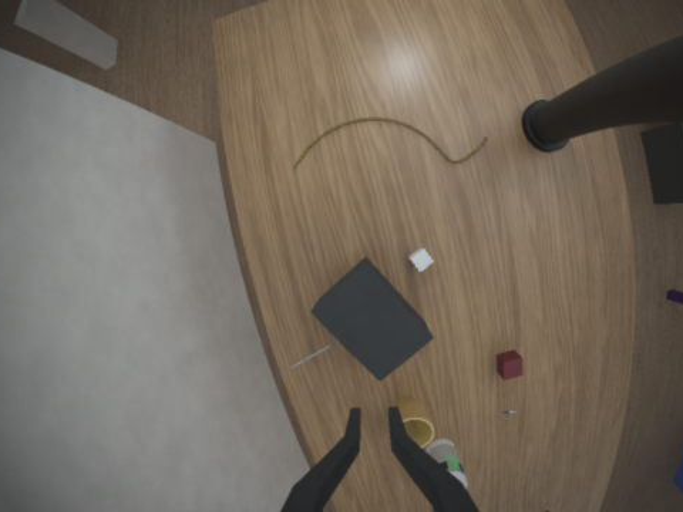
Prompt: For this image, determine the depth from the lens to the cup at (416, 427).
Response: 46.9 cm.

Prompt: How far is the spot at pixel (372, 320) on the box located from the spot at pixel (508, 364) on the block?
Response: 24.7 cm.

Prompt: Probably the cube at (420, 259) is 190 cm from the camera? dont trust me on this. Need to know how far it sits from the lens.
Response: 44.8 cm.

